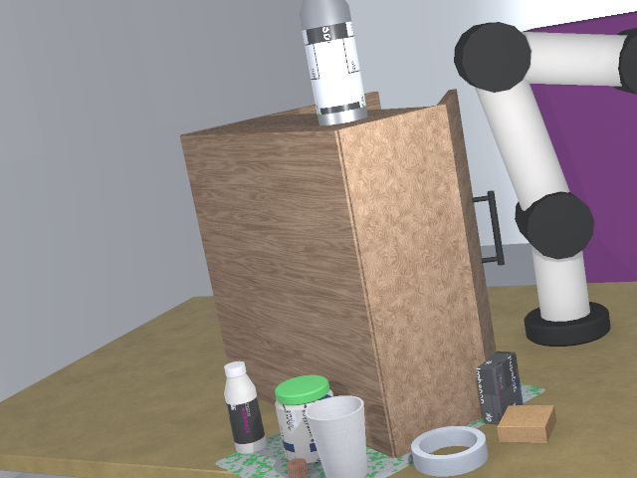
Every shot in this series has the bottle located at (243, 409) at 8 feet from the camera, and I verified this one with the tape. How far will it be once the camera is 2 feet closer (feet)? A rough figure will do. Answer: 6 feet
